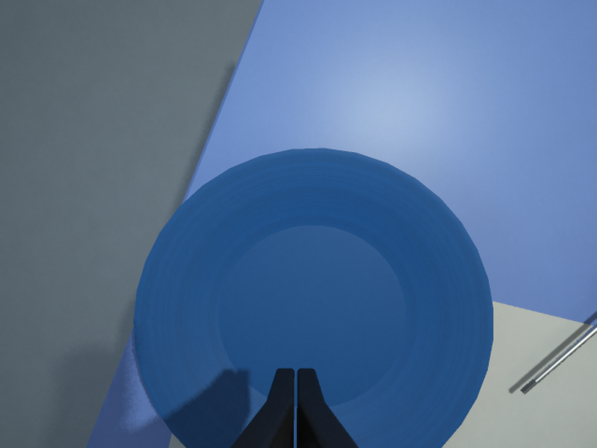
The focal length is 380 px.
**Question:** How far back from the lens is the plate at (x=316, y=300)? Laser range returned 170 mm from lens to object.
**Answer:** 170 mm

